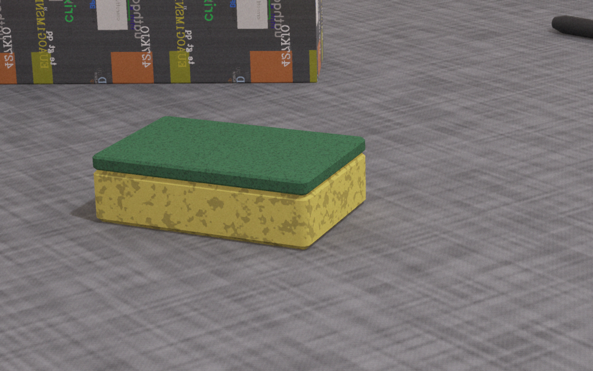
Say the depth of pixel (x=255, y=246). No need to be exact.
63 centimeters
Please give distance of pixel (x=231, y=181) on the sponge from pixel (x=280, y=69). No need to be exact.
24 centimeters
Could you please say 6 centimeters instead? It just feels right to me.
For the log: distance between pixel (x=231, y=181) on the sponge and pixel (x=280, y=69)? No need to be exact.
24 centimeters
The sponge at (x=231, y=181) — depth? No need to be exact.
63 centimeters
